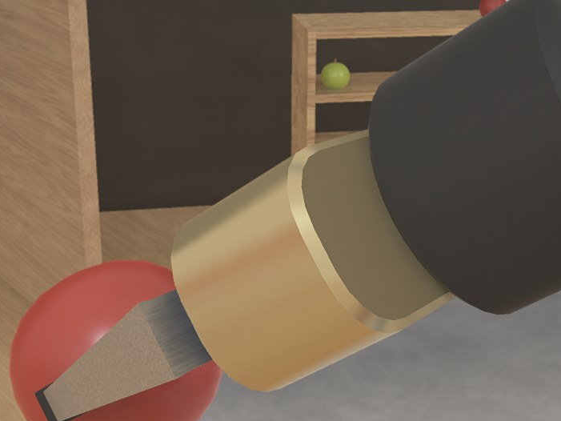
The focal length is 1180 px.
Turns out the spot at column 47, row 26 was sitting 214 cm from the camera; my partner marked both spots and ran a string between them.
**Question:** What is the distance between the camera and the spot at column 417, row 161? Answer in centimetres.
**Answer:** 25.7 cm.

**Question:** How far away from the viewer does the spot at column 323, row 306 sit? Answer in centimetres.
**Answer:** 24.2 cm.

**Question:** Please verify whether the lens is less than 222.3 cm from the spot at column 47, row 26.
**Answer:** Yes.

